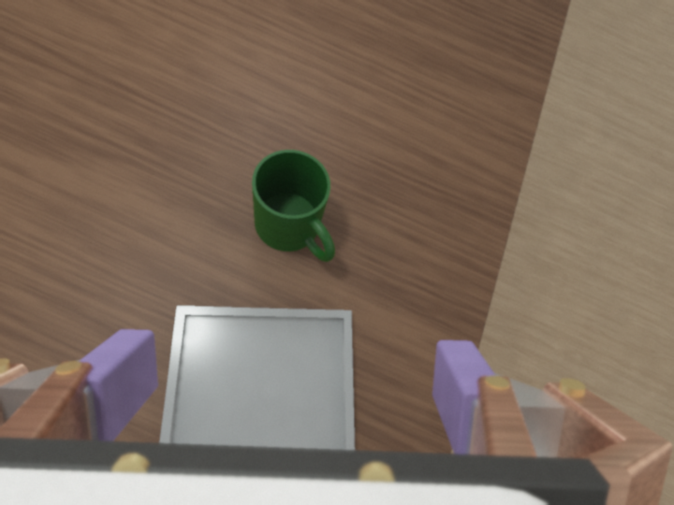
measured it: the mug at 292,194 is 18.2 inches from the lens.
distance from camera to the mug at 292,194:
18.2 inches.
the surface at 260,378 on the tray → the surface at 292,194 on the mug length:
7.9 inches.
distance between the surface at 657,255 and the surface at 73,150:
79.2 inches.
